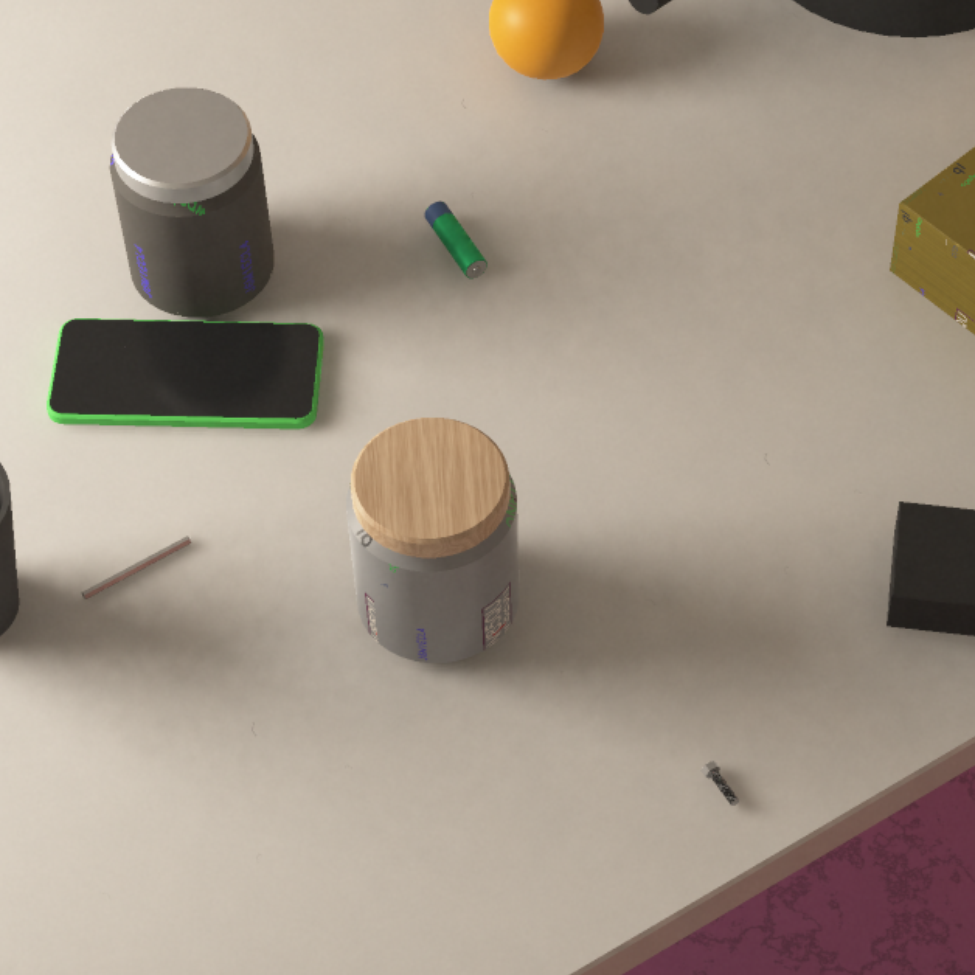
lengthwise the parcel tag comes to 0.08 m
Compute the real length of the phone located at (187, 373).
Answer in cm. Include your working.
Distance: about 147.0 cm
Edge pixels: (54, 370), (321, 376)
Size in the image = sqrt((321 - 54)^2 + (376 - 370)^2) = 267 px
Focal length: about 2730 px
Physical size = distance * size in the image / focal length = 147.0 * 267 / 2730 = 14.4 cm
